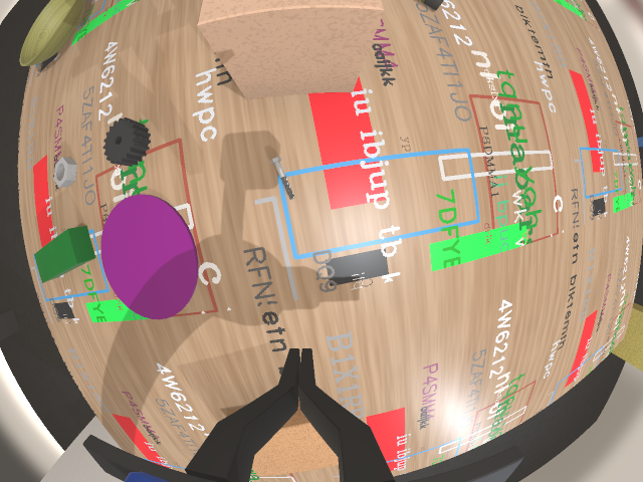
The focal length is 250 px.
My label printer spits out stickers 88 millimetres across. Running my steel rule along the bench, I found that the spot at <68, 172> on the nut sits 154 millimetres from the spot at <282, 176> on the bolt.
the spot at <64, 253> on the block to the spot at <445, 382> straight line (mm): 274
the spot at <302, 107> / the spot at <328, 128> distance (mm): 17
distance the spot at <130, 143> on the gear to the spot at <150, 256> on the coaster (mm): 65
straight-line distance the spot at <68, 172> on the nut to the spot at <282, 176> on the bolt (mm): 154
